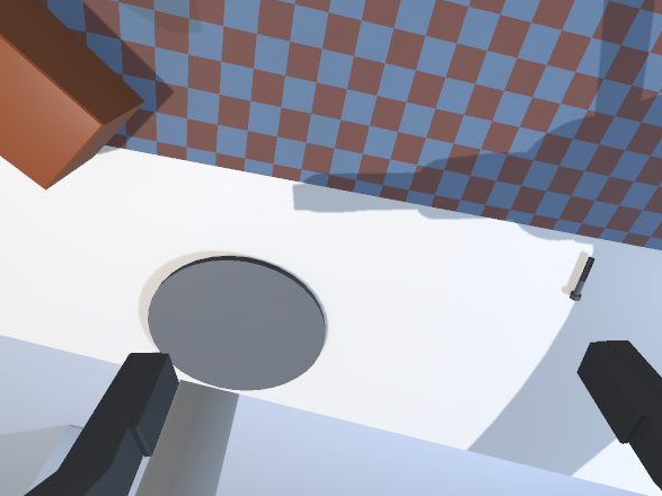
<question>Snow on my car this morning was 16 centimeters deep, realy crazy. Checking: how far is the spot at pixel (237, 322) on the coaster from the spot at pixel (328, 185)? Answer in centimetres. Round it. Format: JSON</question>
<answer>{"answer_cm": 9}</answer>
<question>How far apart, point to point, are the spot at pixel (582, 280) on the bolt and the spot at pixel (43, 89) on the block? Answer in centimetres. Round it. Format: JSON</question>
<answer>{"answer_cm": 24}</answer>
